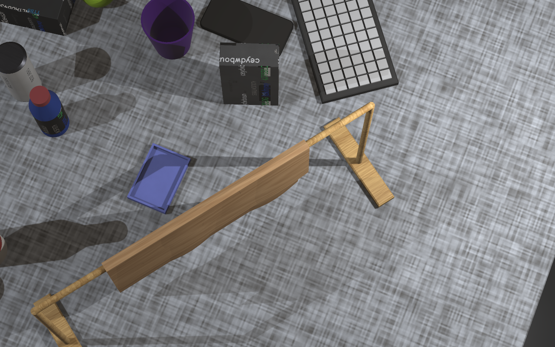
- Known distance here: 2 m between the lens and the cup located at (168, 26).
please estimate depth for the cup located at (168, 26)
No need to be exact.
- 2 m from the camera.
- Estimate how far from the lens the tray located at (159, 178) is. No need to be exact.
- That's 1.9 m.
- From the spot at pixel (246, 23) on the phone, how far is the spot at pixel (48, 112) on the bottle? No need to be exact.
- Straight line: 0.4 m.
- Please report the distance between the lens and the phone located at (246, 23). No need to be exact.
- The depth is 2 m.
